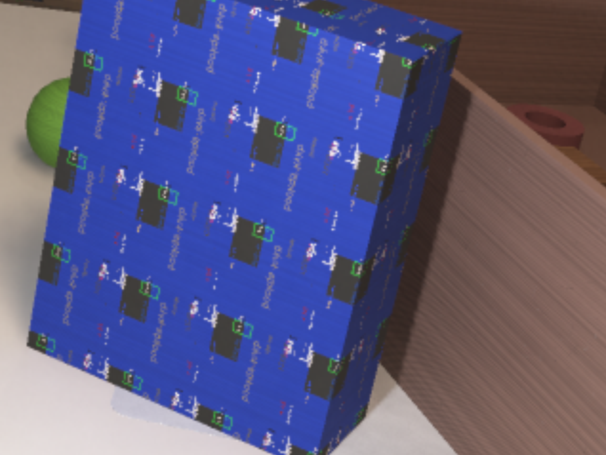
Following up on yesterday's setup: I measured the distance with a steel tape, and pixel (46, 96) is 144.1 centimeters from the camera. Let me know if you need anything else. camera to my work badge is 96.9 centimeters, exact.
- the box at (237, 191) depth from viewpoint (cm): 108.1
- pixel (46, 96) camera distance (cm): 144.1
